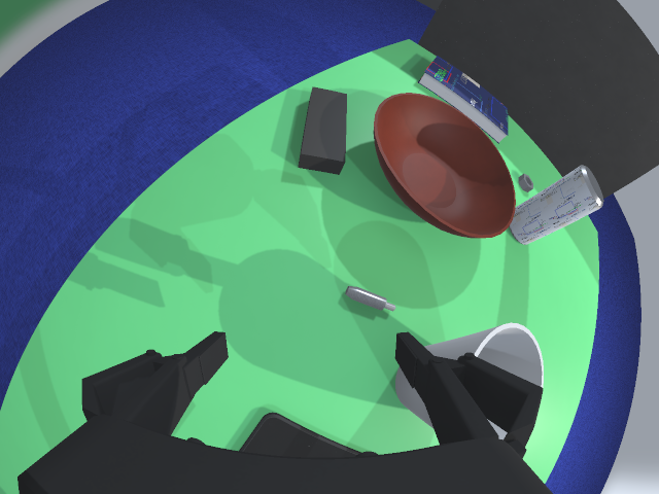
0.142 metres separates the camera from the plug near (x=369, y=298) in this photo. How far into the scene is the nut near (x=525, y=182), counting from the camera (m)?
0.227 metres.

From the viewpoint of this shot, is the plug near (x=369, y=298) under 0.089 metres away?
No.

